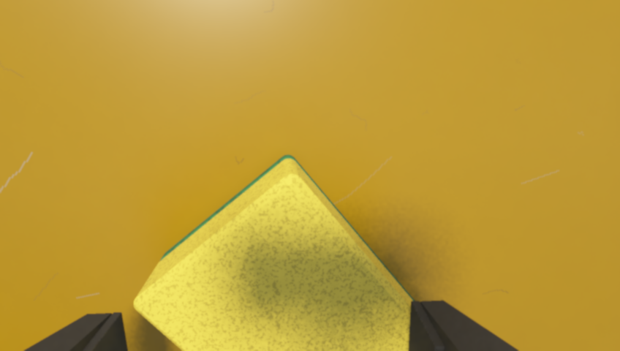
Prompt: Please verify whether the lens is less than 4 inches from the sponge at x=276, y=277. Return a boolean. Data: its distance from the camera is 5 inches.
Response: False

